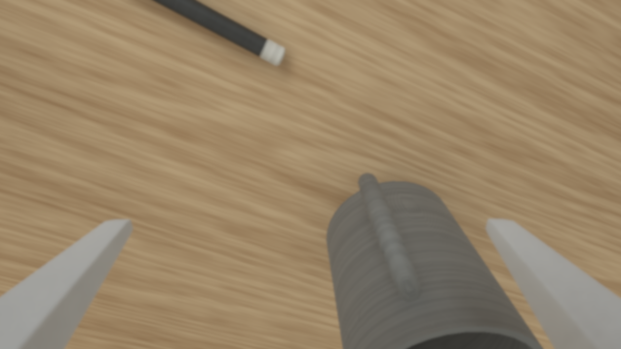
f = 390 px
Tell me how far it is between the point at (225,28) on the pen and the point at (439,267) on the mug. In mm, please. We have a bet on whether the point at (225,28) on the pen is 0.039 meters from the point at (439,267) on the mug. 152
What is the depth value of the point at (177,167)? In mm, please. 234
